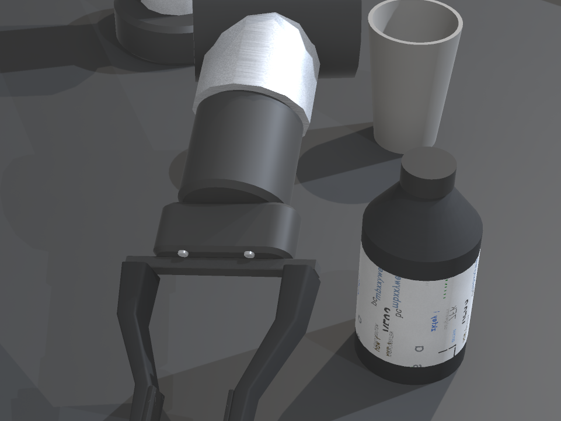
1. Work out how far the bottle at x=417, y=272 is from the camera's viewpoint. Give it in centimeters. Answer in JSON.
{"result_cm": 67.8}
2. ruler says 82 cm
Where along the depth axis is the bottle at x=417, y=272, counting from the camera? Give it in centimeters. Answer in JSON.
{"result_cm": 82}
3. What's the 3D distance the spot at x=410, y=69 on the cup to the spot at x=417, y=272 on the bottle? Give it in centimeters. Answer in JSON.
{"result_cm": 27}
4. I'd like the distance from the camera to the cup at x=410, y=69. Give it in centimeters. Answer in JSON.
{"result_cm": 103.8}
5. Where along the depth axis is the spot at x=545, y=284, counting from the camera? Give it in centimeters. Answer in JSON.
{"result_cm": 97.1}
